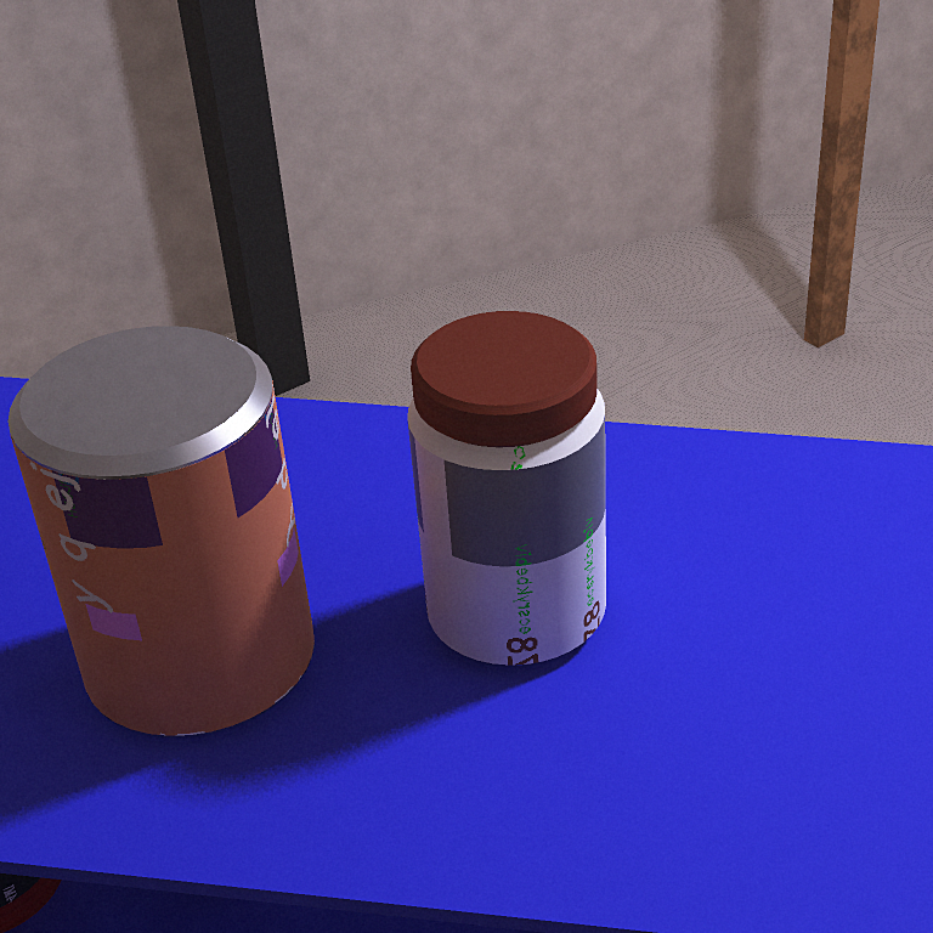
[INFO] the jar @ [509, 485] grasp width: 6 centimeters.
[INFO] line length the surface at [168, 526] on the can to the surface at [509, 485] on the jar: 10 centimeters.
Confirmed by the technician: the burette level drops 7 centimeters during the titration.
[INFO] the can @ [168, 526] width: 7 centimeters.
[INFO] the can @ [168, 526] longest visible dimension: 13 centimeters.
